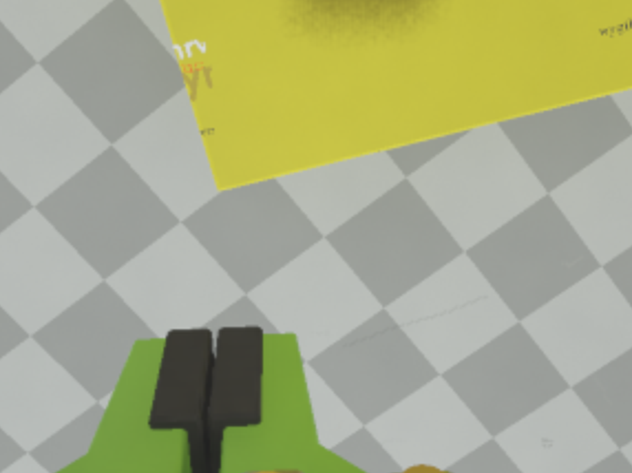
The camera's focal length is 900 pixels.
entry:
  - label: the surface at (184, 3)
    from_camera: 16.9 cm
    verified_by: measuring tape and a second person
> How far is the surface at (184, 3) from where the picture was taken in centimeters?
16.9 cm
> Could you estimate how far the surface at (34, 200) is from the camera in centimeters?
22.9 cm
